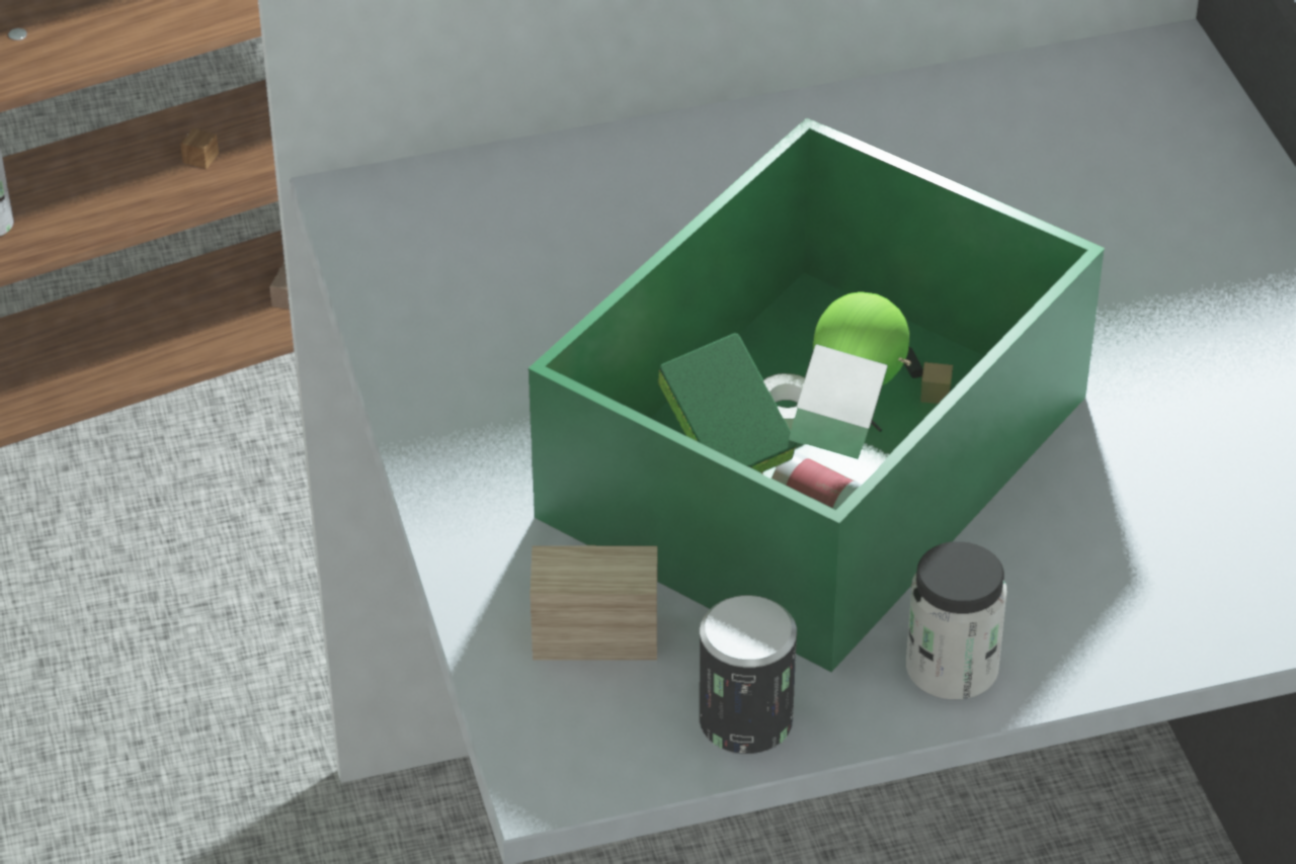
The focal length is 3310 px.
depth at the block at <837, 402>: 2.64 metres
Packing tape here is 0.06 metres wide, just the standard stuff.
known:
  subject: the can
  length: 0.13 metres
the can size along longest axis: 0.13 metres
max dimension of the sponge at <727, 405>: 0.12 metres
